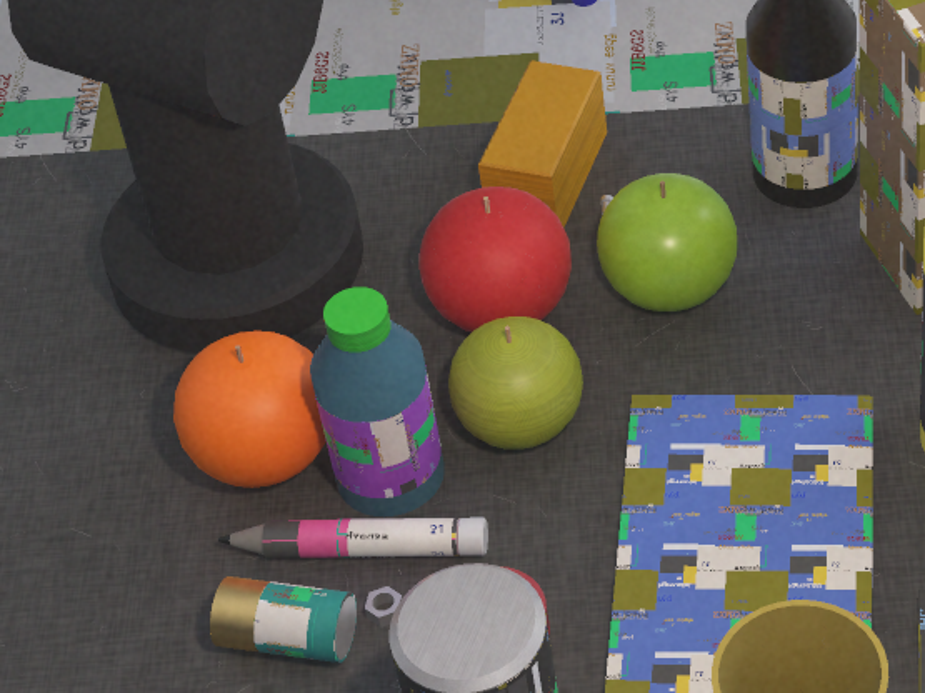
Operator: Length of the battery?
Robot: 66 mm.
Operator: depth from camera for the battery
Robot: 1153 mm.
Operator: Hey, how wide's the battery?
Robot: 31 mm.
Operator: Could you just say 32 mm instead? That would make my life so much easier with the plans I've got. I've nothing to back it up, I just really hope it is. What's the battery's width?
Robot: 31 mm.
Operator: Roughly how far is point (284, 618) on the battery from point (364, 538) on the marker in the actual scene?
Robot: 65 mm.
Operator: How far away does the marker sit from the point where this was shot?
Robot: 1203 mm.
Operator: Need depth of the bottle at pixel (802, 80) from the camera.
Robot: 1315 mm.
